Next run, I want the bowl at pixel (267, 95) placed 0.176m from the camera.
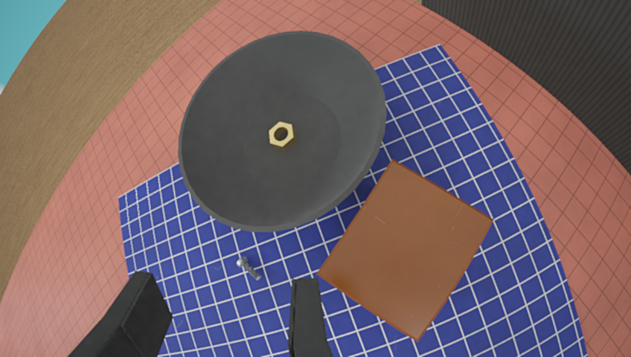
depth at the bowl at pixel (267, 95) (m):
0.216
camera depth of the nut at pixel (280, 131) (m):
0.206
